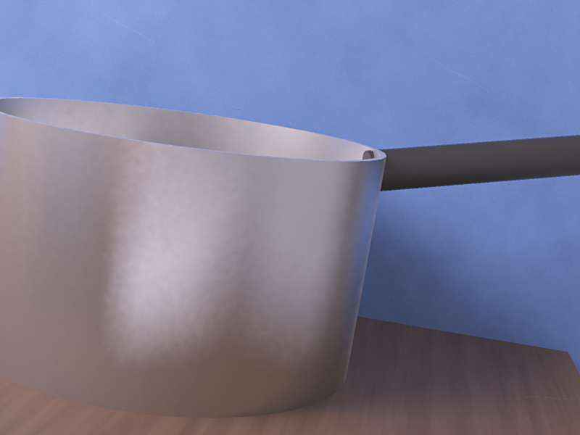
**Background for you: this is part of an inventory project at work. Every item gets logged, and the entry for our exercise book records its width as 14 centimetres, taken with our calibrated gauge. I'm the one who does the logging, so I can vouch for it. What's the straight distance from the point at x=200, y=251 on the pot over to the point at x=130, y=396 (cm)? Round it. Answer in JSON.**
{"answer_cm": 7}

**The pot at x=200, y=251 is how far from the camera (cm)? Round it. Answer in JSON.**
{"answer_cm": 42}

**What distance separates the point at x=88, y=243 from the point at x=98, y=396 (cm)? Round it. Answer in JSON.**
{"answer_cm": 7}

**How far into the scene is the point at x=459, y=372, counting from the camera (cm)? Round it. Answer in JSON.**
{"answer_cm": 56}

